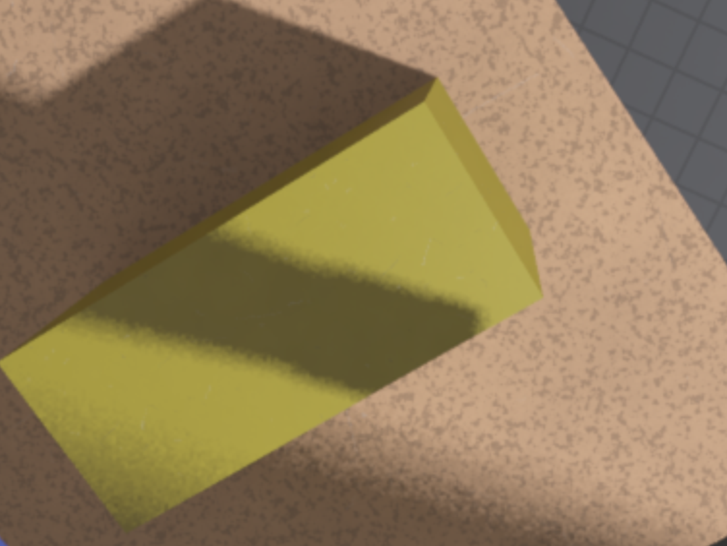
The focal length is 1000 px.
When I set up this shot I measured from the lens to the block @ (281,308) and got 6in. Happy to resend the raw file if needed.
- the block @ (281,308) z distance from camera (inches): 6
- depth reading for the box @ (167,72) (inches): 7
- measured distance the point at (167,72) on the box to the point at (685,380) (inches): 5
